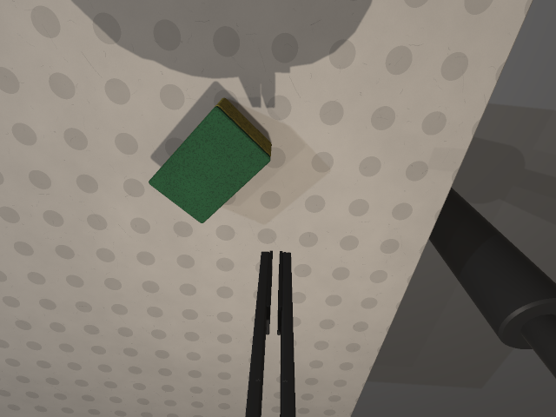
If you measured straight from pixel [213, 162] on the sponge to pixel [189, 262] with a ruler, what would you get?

Estimated: 0.146 m.

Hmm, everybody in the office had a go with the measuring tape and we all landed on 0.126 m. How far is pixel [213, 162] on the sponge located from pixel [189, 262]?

That's given as 0.126 m.

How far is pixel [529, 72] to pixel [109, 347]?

I get 1.2 m.

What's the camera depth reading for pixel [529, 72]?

The camera is 0.867 m from pixel [529, 72].

